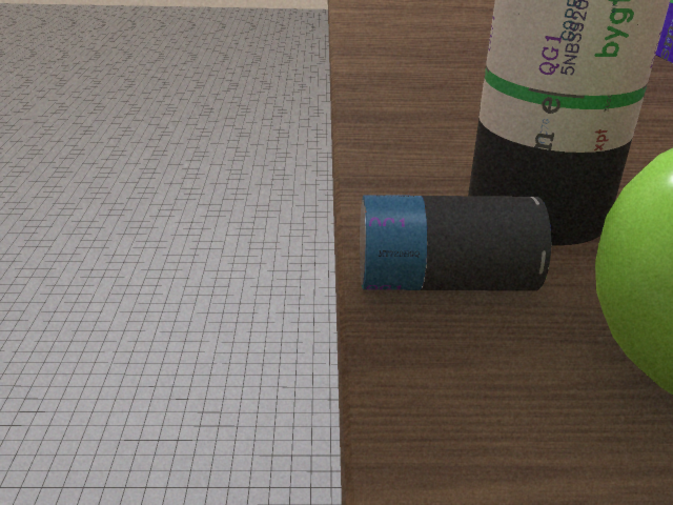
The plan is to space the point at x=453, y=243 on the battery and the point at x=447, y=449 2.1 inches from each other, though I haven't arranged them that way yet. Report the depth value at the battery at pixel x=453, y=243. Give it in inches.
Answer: Approx. 8.7 inches
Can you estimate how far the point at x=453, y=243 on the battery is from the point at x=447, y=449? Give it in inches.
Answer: Approx. 2.7 inches
